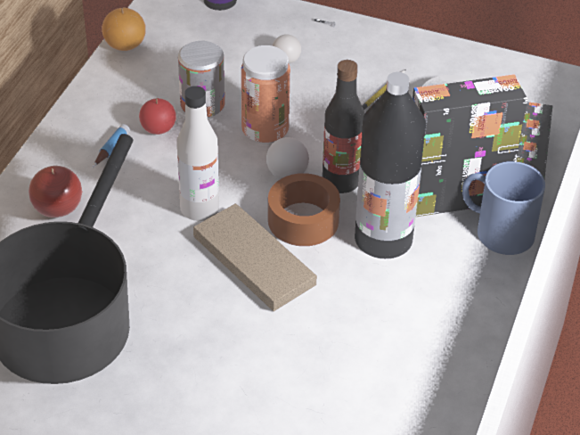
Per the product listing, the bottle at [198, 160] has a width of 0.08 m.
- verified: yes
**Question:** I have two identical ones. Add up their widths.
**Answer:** 0.16 m.

